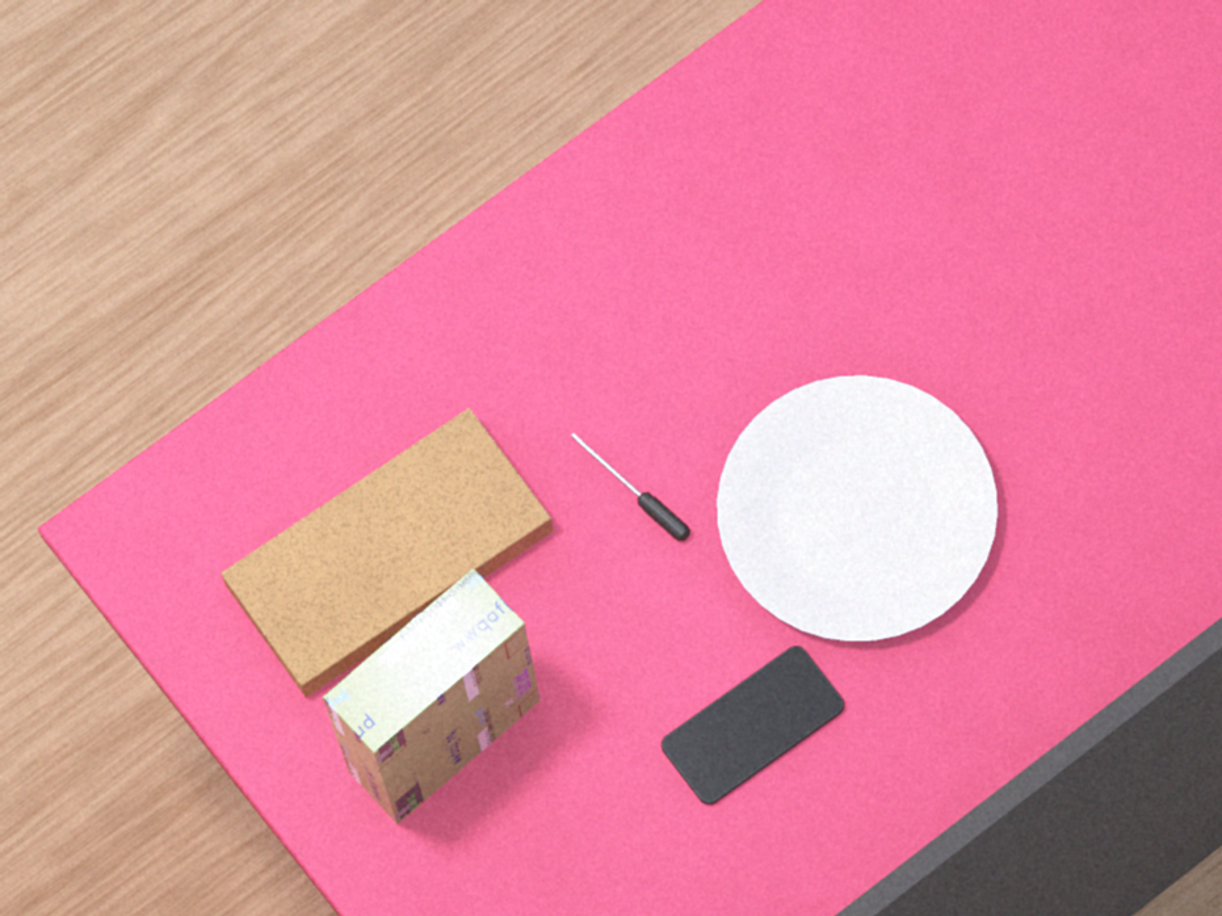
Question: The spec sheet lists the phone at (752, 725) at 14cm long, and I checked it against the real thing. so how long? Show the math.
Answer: Actual size = 14.0 cm, as given
So the length is 14.0 cm.
